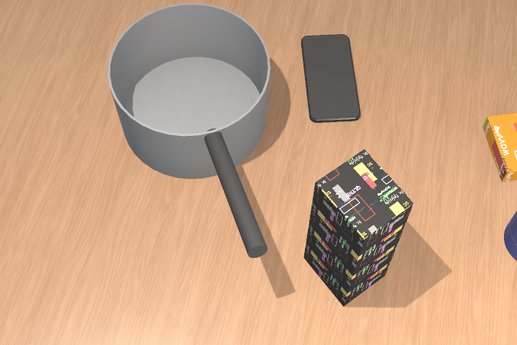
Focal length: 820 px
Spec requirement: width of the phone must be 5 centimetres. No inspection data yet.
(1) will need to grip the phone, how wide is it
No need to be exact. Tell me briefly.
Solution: The true width of the phone is 7 centimetres.
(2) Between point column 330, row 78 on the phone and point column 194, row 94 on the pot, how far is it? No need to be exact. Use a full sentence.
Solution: Taking depth into account, point column 194, row 94 on the pot and point column 330, row 78 on the phone are 19 centimetres apart.
